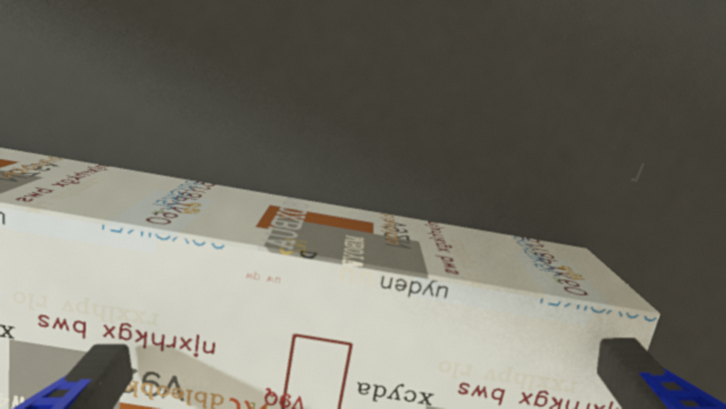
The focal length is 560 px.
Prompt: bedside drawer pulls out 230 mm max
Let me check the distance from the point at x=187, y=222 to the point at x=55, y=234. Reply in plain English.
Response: Just about 28 mm.

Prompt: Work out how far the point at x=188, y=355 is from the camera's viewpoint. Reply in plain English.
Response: It's roughly 130 mm from the lens.

